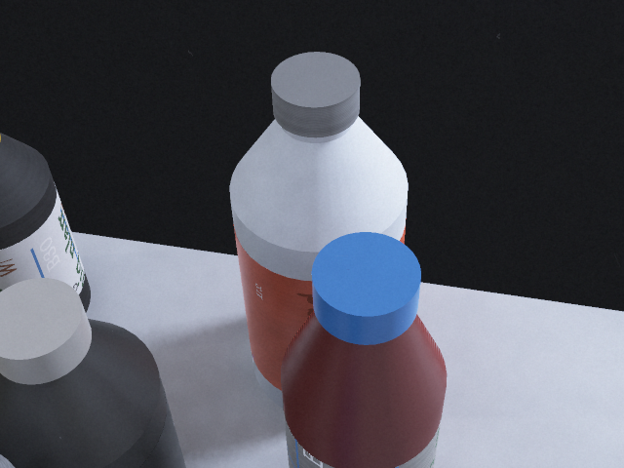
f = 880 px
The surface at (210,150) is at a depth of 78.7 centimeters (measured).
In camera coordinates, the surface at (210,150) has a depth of 78.7 centimeters.
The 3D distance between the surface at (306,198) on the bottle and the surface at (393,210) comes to 3 centimeters.
